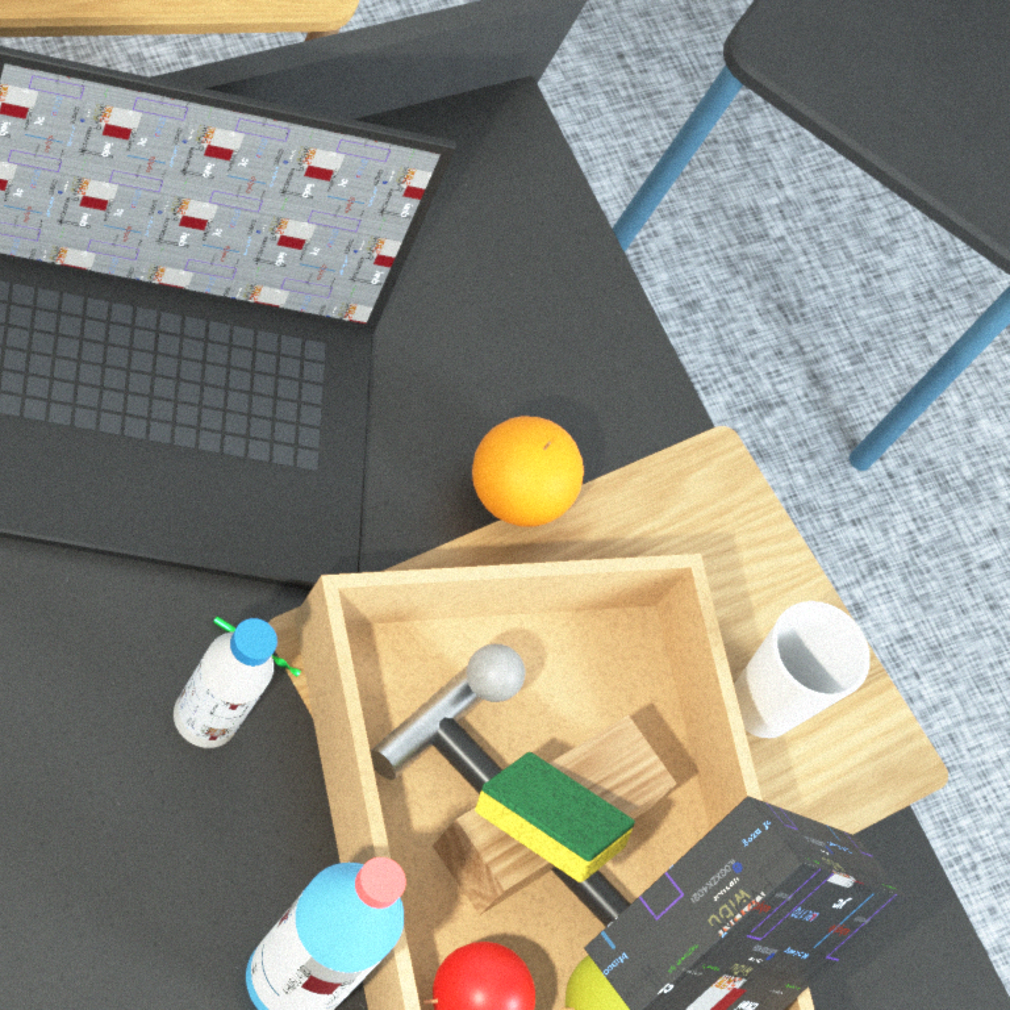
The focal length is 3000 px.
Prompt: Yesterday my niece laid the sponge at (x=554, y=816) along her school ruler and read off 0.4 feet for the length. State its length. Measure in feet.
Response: 0.4 feet.

